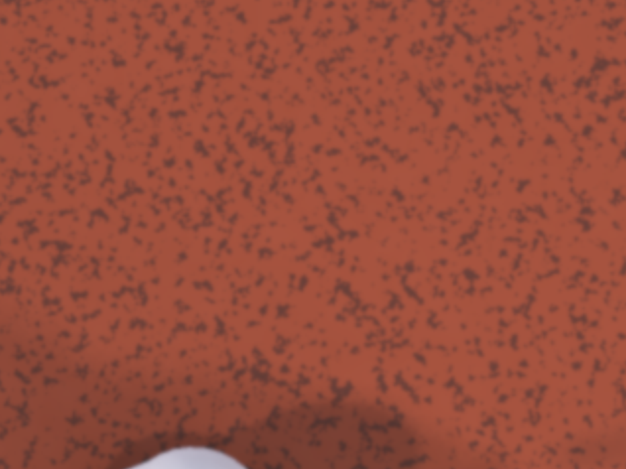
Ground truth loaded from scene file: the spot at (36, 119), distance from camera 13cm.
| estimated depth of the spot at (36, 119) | 13cm |
